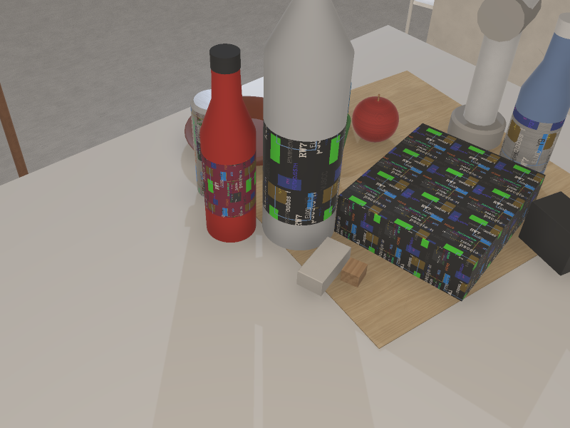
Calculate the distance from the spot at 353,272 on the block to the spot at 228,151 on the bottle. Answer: 0.189 metres
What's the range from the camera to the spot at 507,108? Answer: 0.975 metres
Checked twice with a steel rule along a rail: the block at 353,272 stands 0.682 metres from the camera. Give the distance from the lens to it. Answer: 0.682 metres
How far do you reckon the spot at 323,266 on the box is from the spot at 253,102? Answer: 0.351 metres
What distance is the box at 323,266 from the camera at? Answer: 0.679 metres
